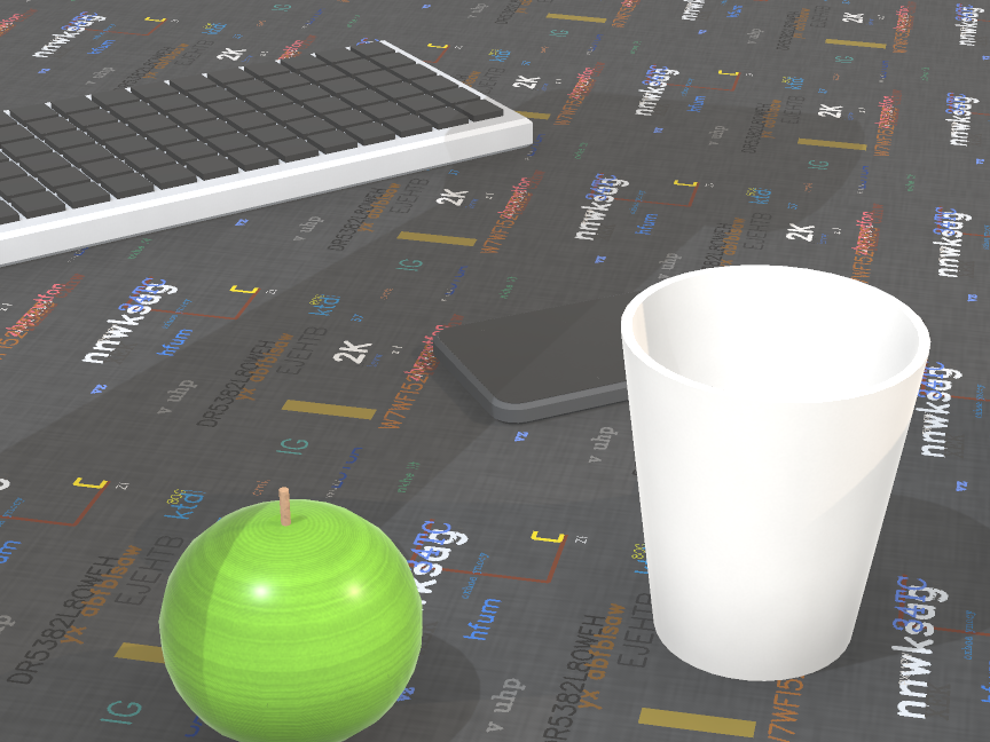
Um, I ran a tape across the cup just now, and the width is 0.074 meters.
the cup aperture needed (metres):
0.074
